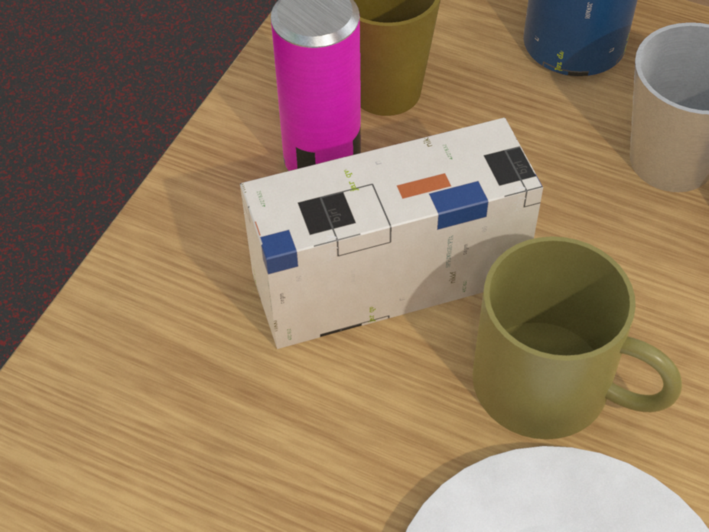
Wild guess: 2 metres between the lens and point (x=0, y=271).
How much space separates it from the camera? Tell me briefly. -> It's about 1.832 metres away.
